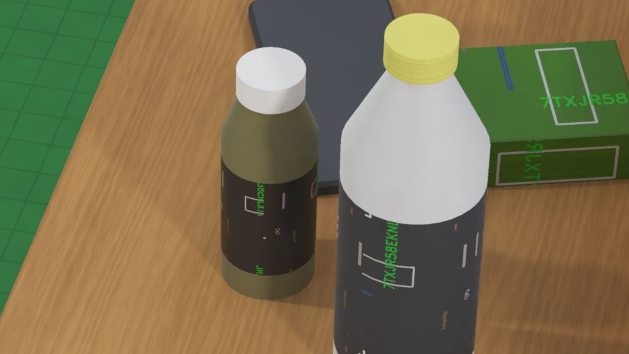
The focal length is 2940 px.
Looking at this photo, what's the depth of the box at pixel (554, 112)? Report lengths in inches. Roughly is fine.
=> about 54in
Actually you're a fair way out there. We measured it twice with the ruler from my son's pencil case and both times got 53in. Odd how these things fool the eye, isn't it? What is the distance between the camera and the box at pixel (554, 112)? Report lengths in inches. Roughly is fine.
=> 53in
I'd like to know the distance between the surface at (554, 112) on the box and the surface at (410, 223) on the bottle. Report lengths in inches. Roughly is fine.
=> about 8in
